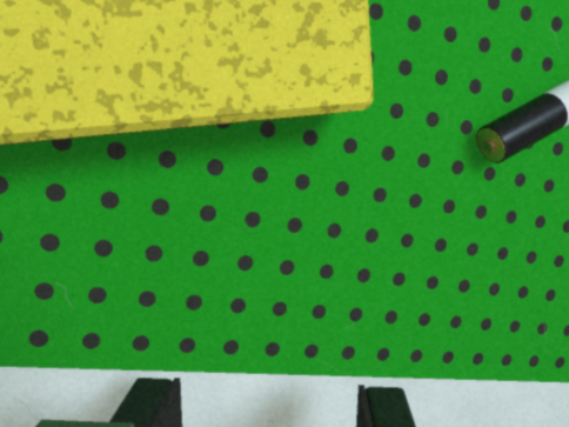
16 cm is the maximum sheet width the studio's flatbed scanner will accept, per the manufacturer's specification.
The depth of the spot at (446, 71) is 17 cm.
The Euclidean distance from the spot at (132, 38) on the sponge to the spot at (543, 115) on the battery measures 14 cm.
